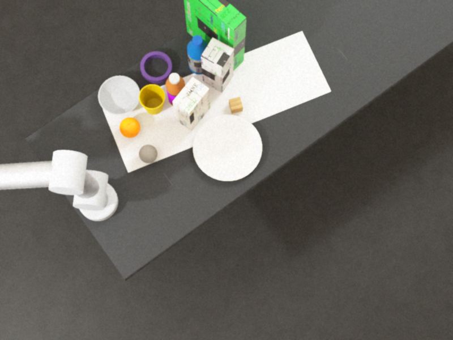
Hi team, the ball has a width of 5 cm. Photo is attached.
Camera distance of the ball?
220 cm
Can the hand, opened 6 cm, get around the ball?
Yep
